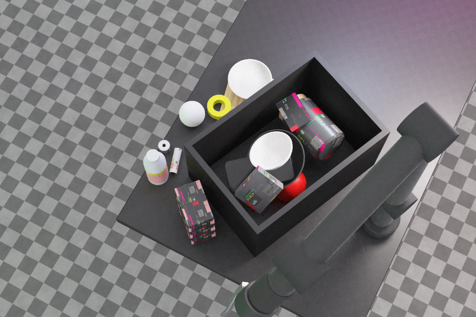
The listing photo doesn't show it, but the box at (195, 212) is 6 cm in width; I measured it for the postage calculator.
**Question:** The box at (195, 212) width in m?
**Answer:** The stated value is 0.06 m.

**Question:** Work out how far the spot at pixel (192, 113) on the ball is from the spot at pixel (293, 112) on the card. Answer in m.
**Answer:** Straight line: 0.24 m.

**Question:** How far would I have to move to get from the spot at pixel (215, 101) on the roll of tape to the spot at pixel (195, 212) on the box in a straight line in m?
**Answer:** I get 0.33 m.

